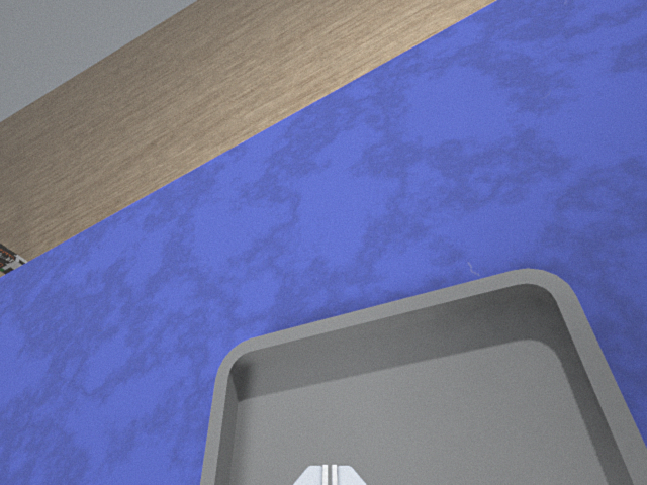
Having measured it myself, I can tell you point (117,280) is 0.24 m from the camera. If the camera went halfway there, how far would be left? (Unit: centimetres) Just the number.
12
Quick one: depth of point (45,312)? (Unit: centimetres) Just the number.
25
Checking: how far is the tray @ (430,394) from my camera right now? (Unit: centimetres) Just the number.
13.2
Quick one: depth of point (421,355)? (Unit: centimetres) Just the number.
14.1
